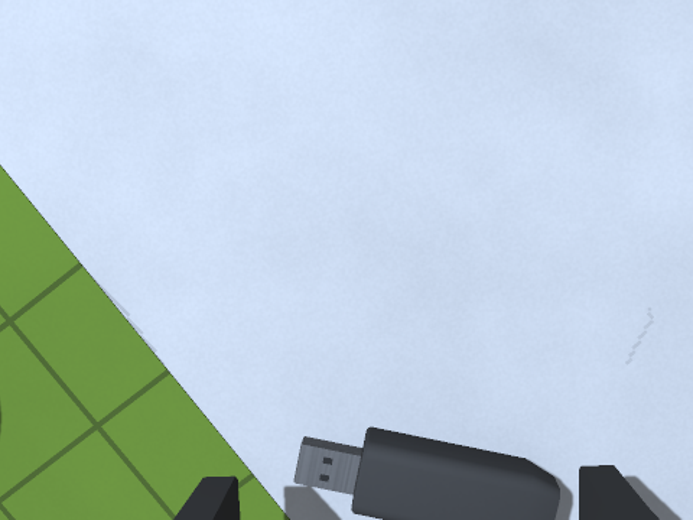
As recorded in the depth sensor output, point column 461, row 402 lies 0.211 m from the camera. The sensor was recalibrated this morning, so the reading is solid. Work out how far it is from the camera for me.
0.211 m
